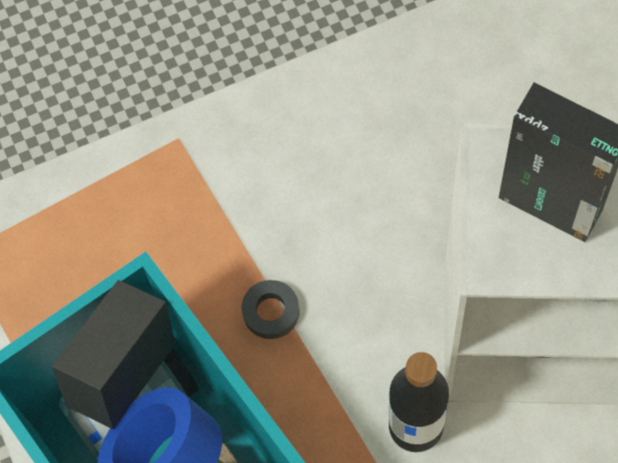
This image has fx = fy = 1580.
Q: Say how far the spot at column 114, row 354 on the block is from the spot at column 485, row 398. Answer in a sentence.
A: A string stretched from the spot at column 114, row 354 on the block to the spot at column 485, row 398 would measure 0.44 m.
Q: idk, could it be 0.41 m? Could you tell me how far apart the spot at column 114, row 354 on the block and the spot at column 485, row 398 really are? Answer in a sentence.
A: The direct distance between the spot at column 114, row 354 on the block and the spot at column 485, row 398 works out to 0.44 m.
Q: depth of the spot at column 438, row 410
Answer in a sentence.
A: The z-distance from the camera to the spot at column 438, row 410 is 1.56 m.
